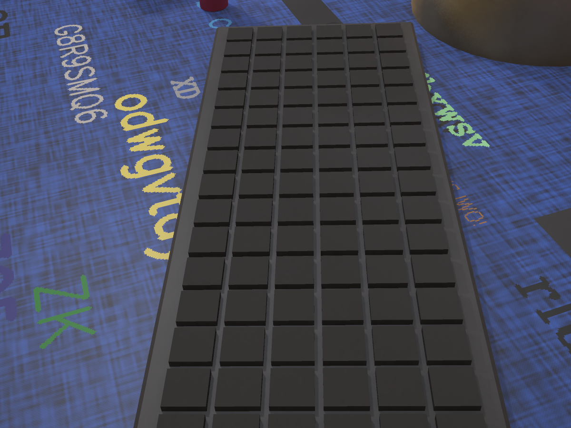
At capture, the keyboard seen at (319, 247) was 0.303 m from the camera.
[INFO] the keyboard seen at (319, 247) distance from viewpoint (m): 0.303
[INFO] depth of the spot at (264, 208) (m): 0.319
